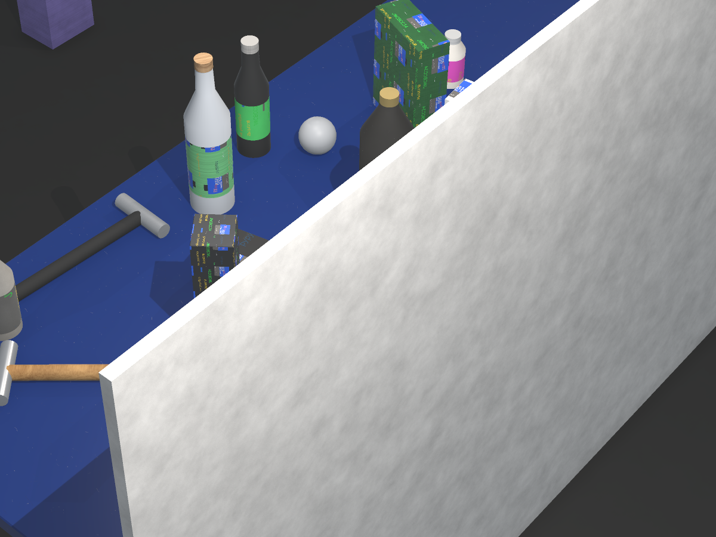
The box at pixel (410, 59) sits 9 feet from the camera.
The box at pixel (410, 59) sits 9 feet from the camera.
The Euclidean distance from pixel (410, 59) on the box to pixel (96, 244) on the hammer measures 2 feet.
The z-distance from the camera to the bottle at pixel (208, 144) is 9 feet.
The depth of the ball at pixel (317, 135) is 9 feet.
